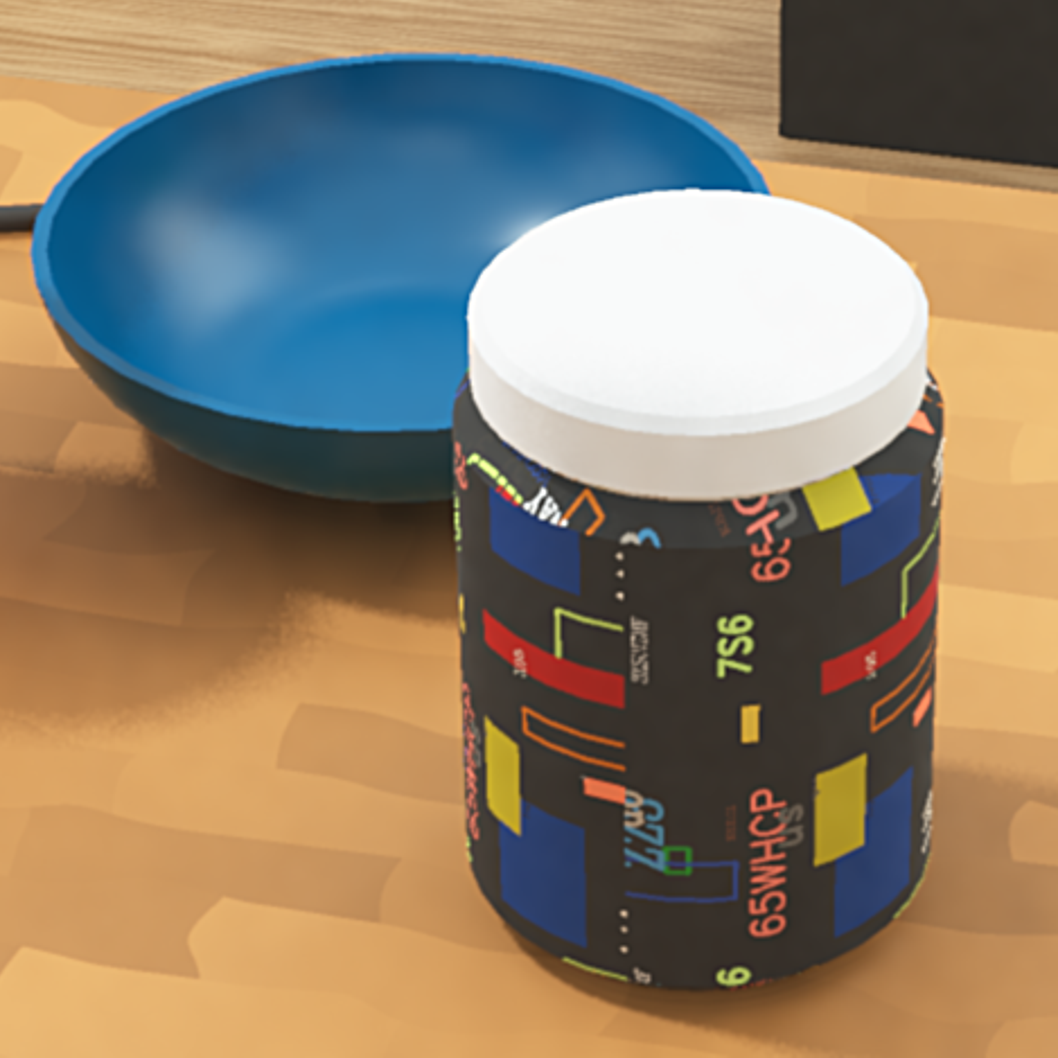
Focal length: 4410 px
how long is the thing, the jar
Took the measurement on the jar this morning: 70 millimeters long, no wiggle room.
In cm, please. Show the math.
Physical size ≈ 7.0 cm (from the question)
There's nothing to calculate: the length is 7.0 cm.
